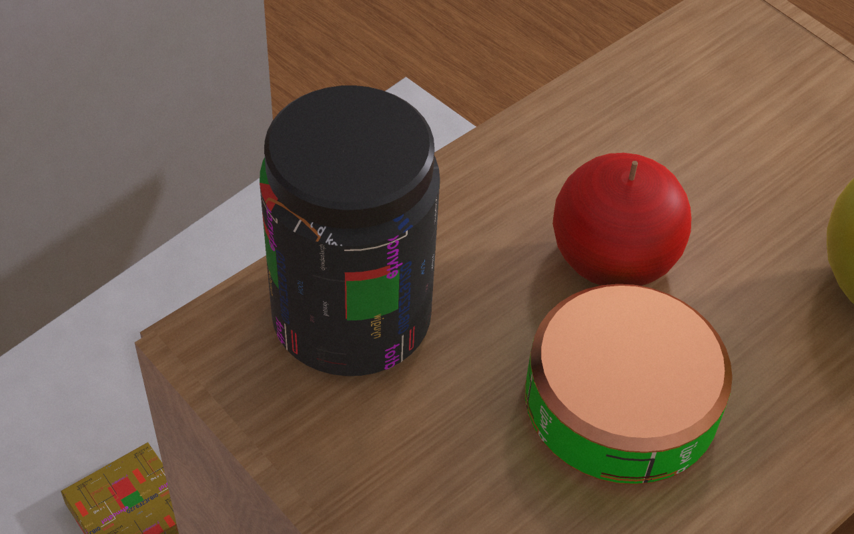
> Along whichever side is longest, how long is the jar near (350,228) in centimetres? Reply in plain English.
Along its longest axis, the jar near (350,228) measures 12.8 cm.
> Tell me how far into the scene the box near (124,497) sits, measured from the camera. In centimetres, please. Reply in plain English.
The box near (124,497) has a depth from the camera of 109.7 cm.
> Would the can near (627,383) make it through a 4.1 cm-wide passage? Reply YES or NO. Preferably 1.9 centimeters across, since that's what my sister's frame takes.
NO
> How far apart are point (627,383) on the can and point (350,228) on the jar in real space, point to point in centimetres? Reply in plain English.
A string stretched from point (627,383) on the can to point (350,228) on the jar would measure 13.5 cm.
